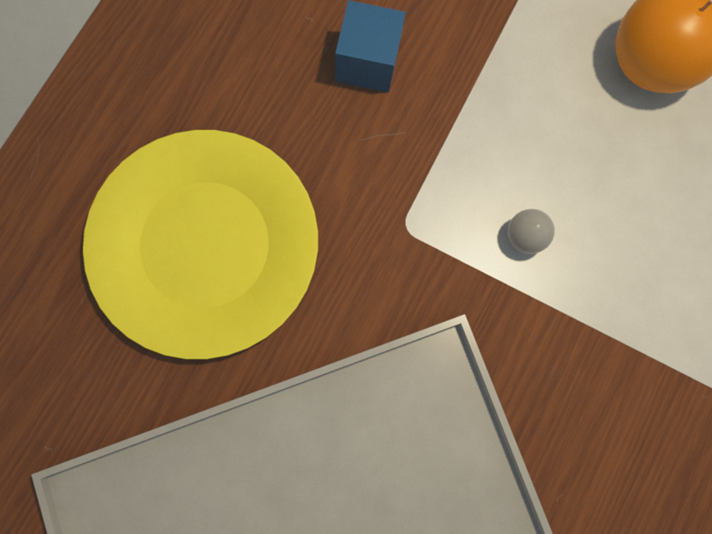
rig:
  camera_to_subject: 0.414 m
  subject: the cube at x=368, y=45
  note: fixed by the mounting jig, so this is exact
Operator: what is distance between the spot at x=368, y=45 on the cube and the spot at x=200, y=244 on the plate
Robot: 0.176 m
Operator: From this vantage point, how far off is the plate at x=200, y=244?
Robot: 0.423 m
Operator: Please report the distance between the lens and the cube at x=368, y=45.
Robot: 0.414 m
